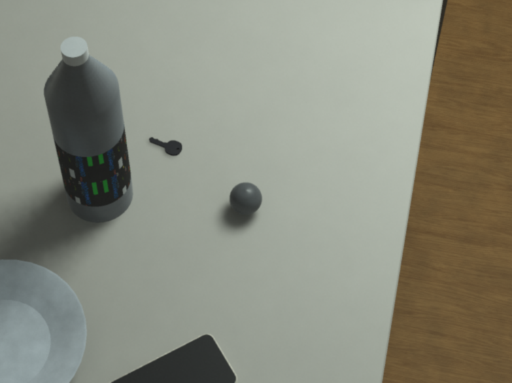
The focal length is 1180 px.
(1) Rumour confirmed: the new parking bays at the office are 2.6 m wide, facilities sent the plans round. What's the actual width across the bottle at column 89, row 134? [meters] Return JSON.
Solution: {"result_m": 0.09}
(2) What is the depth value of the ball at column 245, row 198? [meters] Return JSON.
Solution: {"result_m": 1.52}
